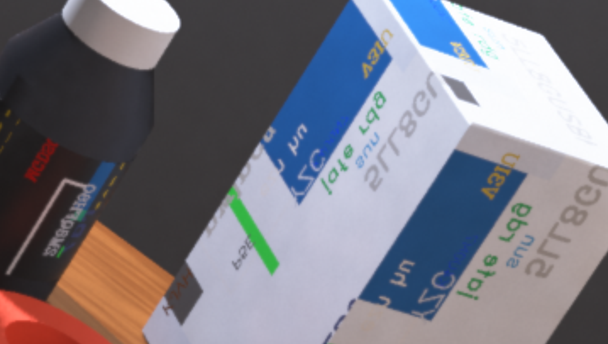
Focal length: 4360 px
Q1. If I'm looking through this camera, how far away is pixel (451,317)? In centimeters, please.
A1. About 120.5cm.

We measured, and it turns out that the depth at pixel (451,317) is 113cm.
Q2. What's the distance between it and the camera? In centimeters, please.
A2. 113cm.

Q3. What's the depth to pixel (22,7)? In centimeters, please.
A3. About 148.7cm.

